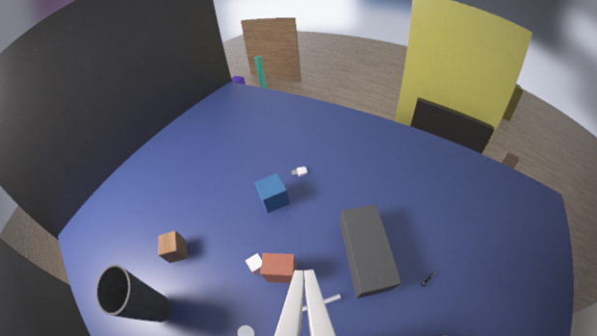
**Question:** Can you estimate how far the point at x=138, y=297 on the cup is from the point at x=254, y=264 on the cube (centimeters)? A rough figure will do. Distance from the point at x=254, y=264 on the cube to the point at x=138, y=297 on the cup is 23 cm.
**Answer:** 23

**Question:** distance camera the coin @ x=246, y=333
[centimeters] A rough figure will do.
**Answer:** 32

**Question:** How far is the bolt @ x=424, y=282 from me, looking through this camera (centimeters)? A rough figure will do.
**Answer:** 34

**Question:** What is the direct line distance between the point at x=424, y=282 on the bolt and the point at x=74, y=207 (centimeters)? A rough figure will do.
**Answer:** 111

